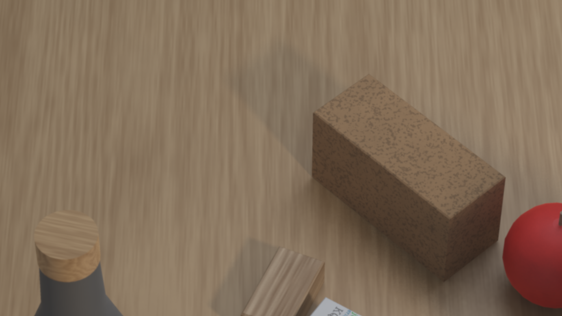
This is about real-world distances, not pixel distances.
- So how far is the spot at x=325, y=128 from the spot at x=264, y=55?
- 0.13 metres
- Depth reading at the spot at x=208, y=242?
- 1.33 metres
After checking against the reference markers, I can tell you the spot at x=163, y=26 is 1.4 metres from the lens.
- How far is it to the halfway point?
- 0.7 metres
